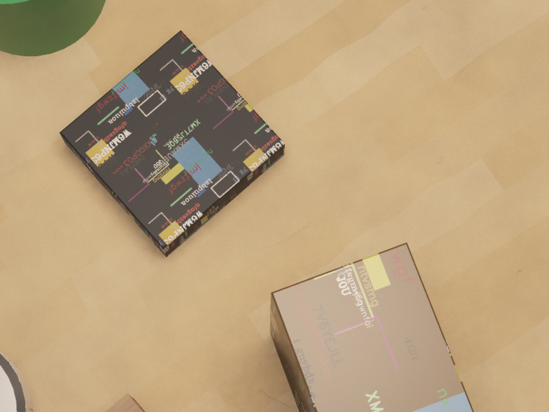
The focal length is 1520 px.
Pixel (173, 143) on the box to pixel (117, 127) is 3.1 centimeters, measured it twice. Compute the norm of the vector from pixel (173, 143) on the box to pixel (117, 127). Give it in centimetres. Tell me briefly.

3.1 cm, going by the figure you gave.

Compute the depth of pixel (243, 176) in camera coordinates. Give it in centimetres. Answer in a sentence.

The depth is 80.9 cm.

